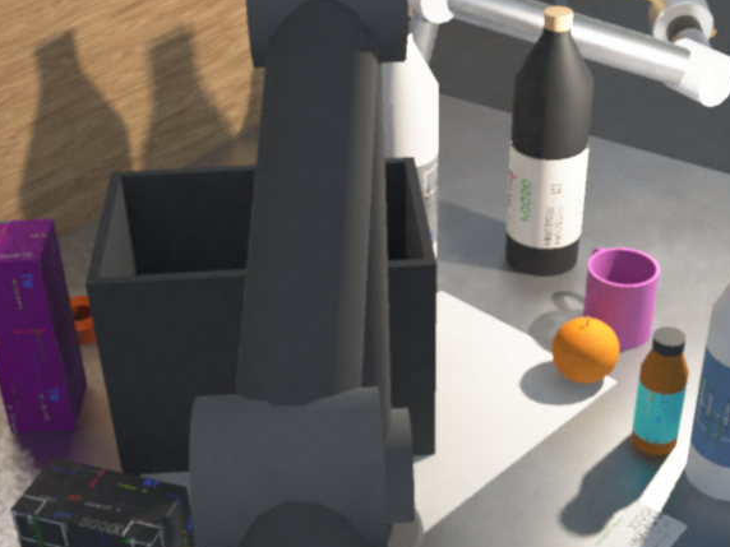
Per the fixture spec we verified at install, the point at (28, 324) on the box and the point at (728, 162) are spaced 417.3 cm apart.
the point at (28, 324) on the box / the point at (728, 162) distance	417.3 cm
